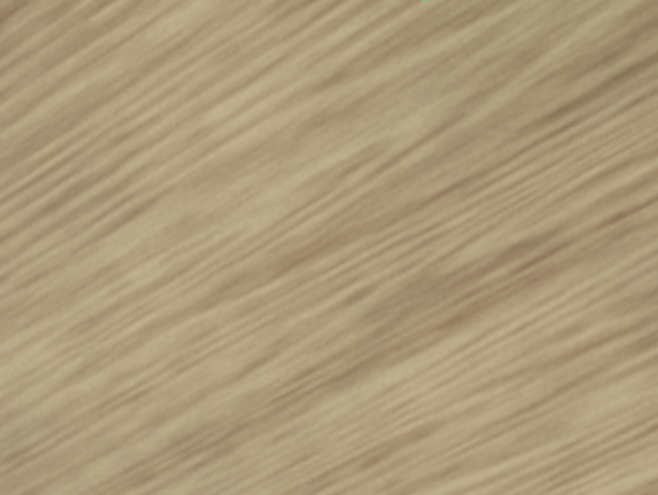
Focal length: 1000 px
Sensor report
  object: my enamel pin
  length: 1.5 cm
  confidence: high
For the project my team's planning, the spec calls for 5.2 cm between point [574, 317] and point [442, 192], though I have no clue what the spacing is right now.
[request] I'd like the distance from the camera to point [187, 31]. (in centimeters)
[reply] 15.9 cm
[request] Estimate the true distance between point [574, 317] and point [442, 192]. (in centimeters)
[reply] 3.7 cm
